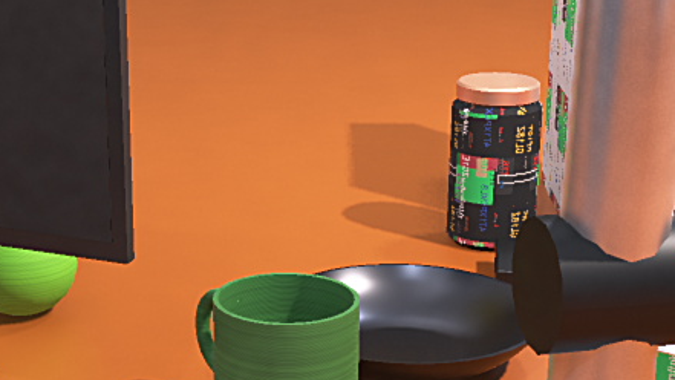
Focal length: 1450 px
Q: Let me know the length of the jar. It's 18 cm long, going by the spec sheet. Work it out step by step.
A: True size ≈ 18.0 cm (given)
There's nothing to calculate: the length is 18.0 cm.
